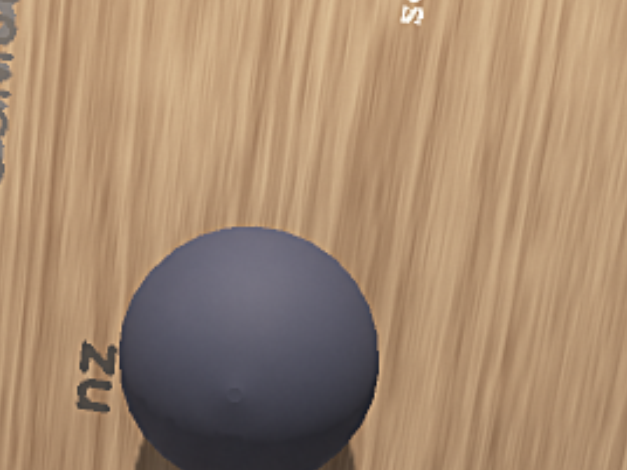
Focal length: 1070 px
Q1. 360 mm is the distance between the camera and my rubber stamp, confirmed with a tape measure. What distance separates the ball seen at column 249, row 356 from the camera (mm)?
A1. 241 mm

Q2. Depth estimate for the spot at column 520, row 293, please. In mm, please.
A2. 303 mm

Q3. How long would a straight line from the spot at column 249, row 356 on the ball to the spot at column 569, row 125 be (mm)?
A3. 115 mm

